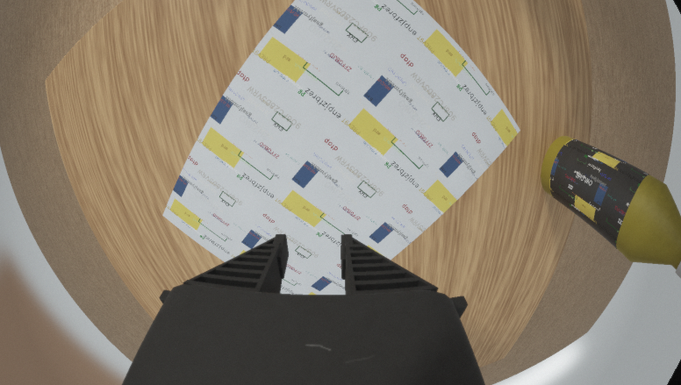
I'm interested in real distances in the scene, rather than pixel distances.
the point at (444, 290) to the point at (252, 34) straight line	0.32 metres
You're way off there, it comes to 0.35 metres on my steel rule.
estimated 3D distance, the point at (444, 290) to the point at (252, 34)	0.35 metres
